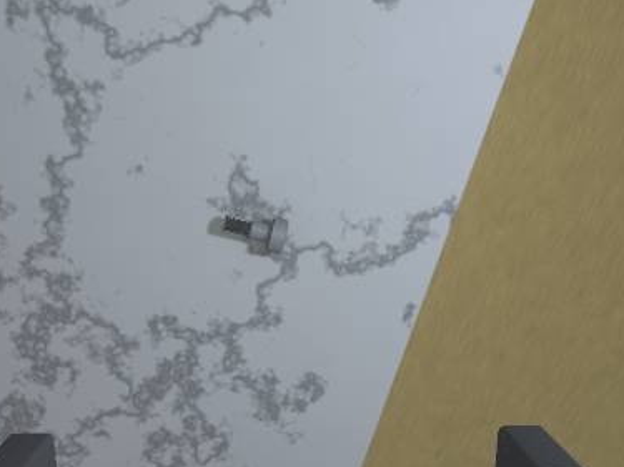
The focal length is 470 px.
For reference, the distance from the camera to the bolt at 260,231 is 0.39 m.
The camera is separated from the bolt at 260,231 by 0.39 m.
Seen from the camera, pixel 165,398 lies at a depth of 0.44 m.
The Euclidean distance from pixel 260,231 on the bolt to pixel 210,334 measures 0.12 m.
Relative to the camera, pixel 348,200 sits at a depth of 0.42 m.
